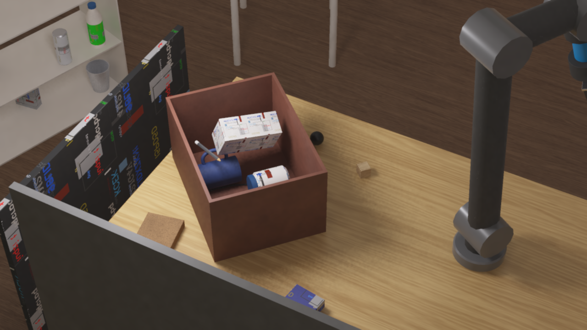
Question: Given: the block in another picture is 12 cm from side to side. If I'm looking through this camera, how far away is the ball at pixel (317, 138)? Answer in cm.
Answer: Roughly 292 cm.

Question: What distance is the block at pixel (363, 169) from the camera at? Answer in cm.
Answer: That's 283 cm.

